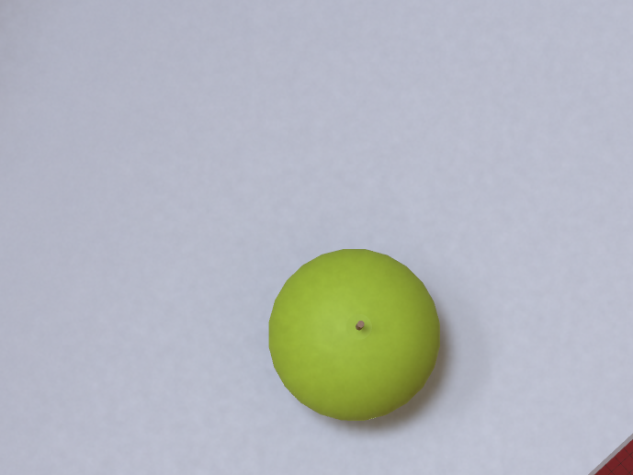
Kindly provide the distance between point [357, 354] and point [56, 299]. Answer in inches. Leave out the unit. 5.3
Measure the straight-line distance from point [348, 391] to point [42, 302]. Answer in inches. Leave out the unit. 5.4
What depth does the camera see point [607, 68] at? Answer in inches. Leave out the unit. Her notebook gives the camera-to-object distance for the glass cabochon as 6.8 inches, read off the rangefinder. 26
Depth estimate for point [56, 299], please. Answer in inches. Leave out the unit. 25
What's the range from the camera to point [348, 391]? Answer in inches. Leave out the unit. 22.9
